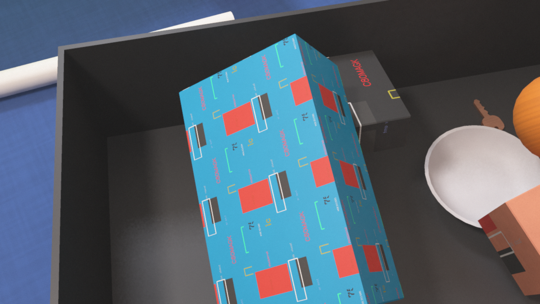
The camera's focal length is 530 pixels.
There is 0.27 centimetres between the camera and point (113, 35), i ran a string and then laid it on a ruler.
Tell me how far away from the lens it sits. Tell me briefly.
Roughly 58 centimetres. The 0.27 centimetres figure must have the wrong number or unit.

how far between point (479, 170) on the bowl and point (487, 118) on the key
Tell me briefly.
Close to 6 centimetres.

